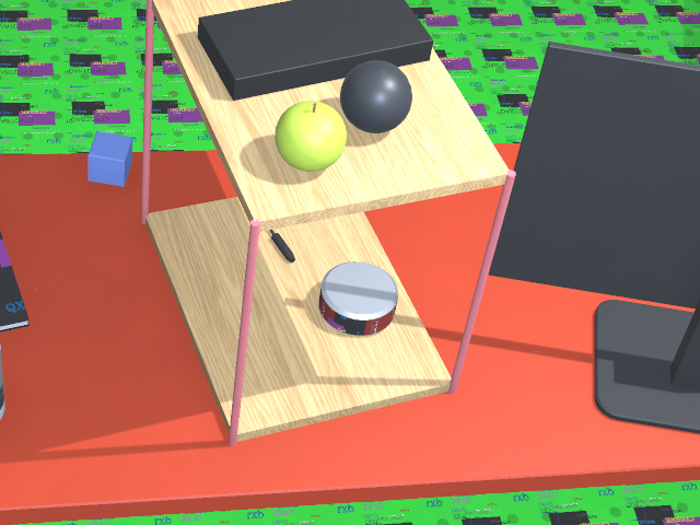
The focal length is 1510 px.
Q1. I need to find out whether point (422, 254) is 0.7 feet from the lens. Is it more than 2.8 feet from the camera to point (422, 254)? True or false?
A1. True

